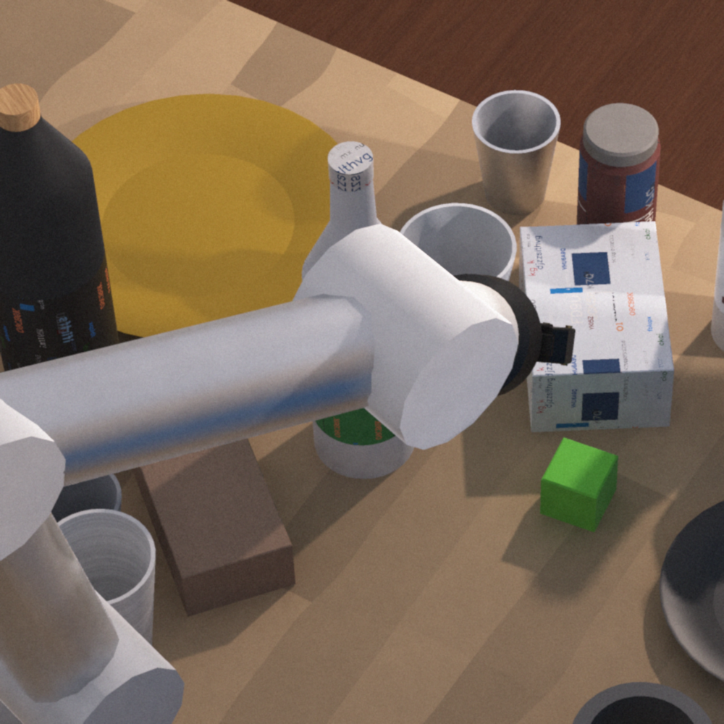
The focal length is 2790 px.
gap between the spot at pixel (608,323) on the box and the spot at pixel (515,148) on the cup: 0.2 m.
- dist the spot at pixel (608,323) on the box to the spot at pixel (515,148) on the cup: 0.2 m.
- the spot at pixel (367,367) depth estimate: 1.3 m.
